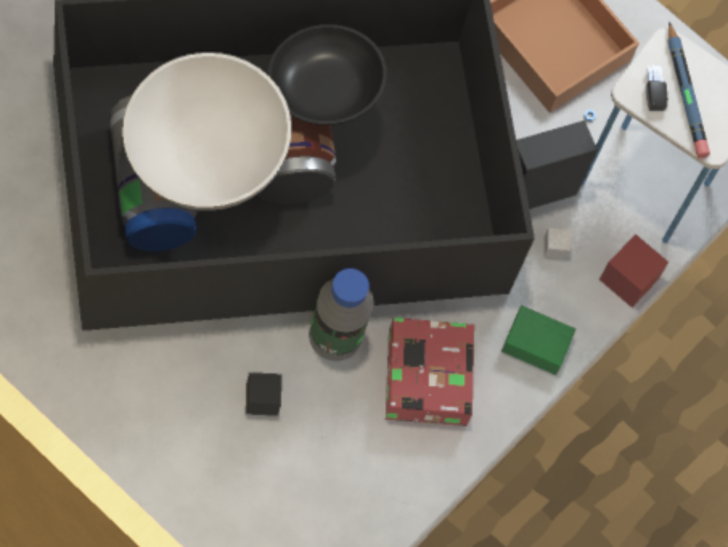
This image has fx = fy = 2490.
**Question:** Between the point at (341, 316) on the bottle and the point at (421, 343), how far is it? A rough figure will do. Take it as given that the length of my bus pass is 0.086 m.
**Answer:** 0.1 m.

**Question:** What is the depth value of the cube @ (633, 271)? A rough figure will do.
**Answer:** 2.2 m.

